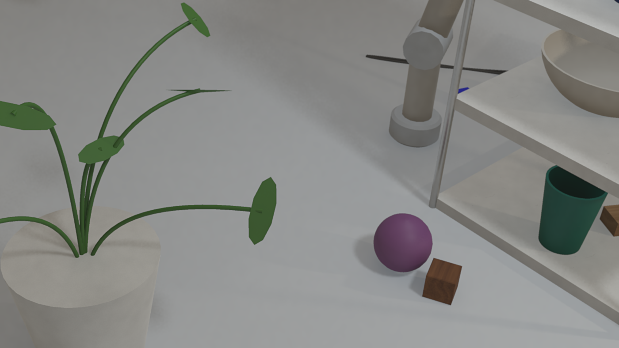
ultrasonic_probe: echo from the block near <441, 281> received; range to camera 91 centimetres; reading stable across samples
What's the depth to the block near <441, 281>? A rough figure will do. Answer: 91 centimetres
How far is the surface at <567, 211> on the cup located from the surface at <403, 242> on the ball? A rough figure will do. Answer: 19 centimetres
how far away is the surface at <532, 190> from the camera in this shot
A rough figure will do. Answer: 109 centimetres
